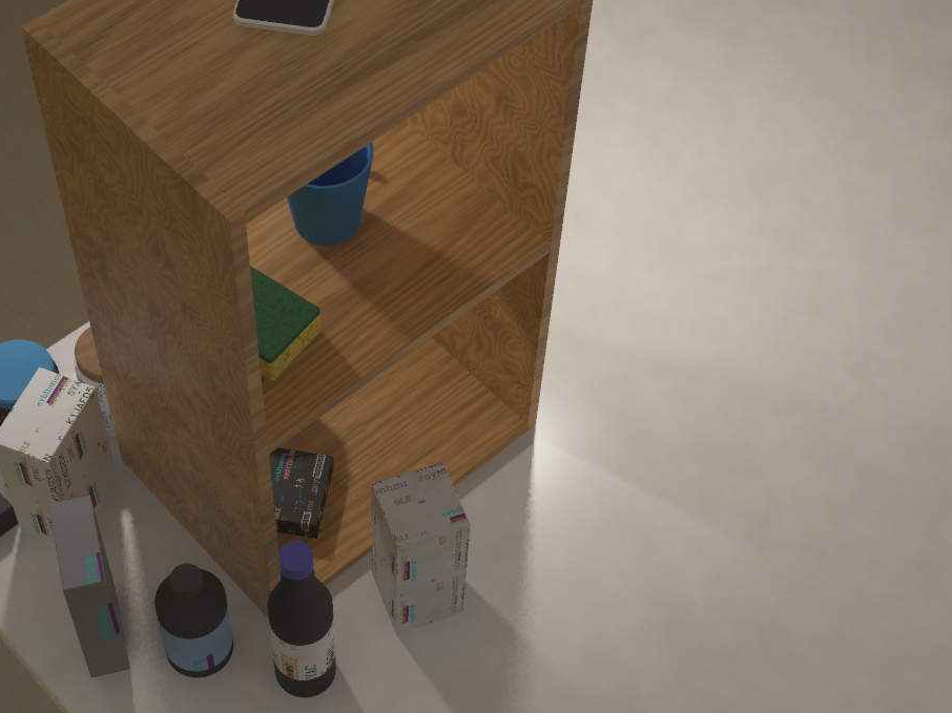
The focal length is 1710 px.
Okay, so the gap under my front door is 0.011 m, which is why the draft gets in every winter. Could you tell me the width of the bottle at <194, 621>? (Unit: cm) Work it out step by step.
Distance from the camera ≈ 160.4 cm
Endpoints: (160, 627), (228, 613)
Size in the image = √((228 - 160)² + (627 - 613)²) = 69 px
Physical size = distance from the camera × size in the image / focal length = 160.4 × 69 / 1710 = 6.5 cm
